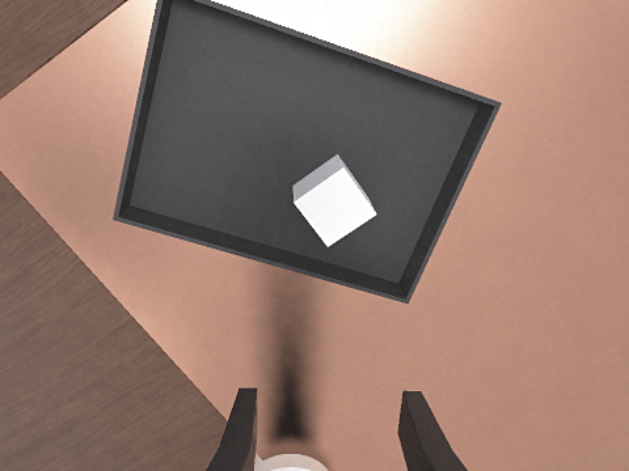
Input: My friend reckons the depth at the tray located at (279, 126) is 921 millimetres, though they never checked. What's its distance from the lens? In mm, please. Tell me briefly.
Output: Looks like 376 millimetres.
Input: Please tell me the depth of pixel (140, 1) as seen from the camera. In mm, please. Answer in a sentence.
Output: The depth is 342 millimetres.
